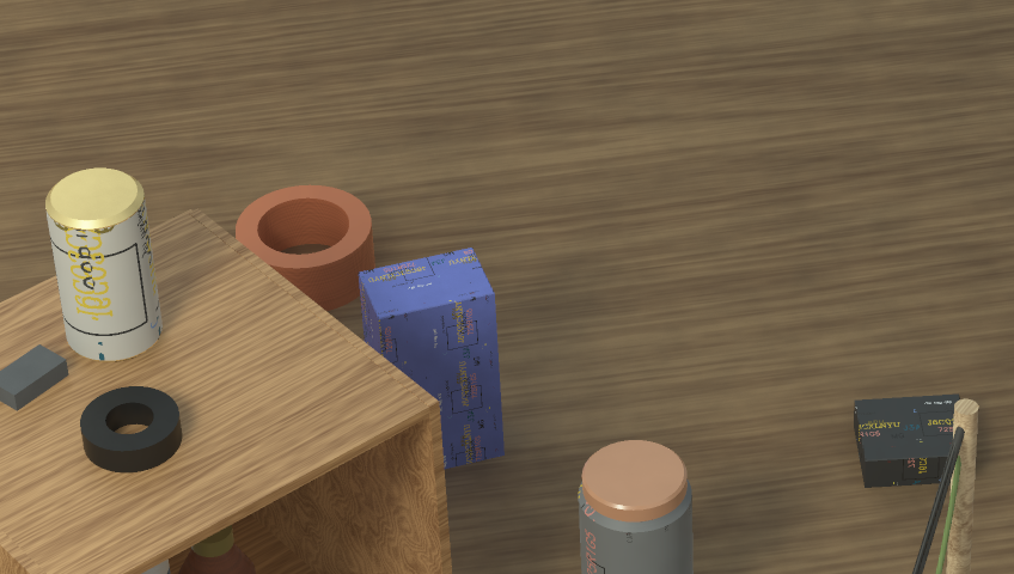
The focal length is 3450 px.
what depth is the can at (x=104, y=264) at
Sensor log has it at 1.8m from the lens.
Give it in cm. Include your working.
Depth = 180.0 cm (your figure)
There's nothing to calculate: the depth is 180.0 cm.
